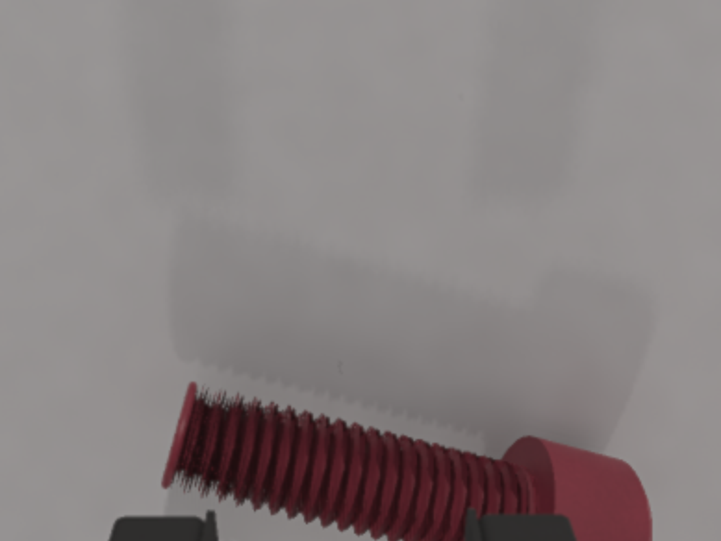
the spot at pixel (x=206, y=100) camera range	5in
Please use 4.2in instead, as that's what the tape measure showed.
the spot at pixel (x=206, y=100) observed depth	4.2in
